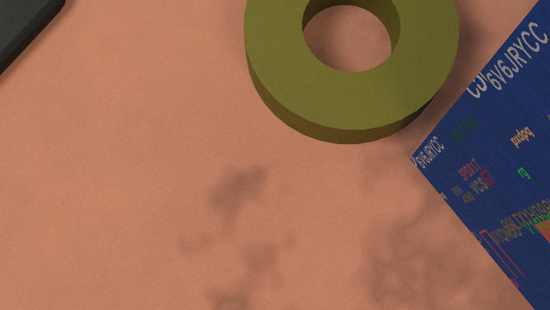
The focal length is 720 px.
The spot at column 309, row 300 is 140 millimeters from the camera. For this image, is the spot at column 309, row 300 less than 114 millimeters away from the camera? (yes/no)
no
